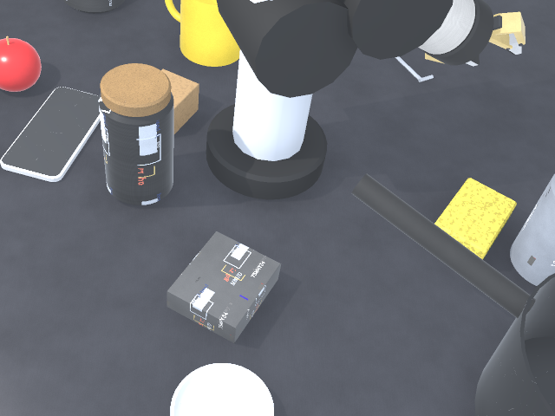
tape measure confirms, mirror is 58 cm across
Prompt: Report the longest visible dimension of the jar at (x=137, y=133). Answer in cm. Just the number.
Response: 14.6

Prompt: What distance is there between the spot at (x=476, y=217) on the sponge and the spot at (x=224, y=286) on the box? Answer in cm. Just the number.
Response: 28.2

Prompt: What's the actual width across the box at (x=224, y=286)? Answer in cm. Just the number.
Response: 7.6

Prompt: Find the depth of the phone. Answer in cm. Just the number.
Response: 76.5

